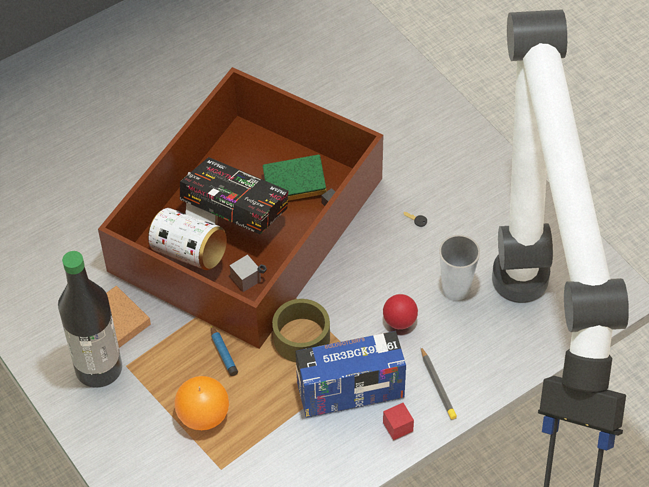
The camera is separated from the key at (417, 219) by 9.1 feet.
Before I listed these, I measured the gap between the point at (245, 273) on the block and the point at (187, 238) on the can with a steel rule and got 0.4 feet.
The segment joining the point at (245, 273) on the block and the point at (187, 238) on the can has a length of 0.4 feet.
